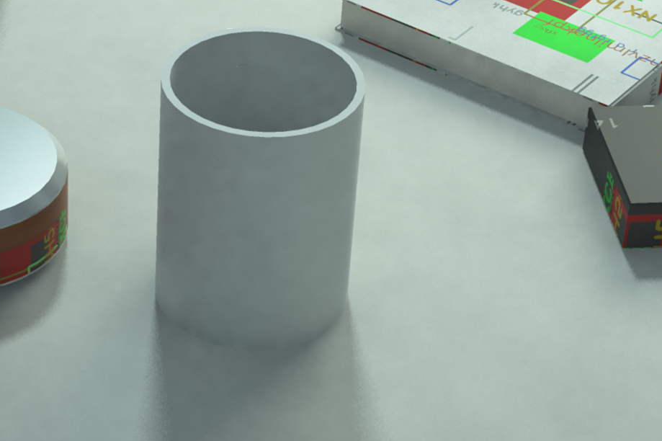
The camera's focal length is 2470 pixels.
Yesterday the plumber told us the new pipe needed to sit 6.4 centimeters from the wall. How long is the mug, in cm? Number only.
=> 11.6
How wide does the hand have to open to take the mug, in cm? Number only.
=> 7
